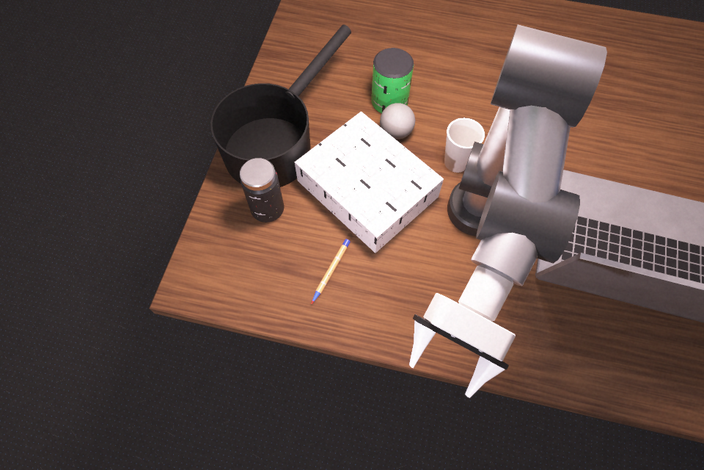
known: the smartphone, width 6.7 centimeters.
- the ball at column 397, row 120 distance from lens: 95.1 centimeters
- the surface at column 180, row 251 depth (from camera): 89.8 centimeters
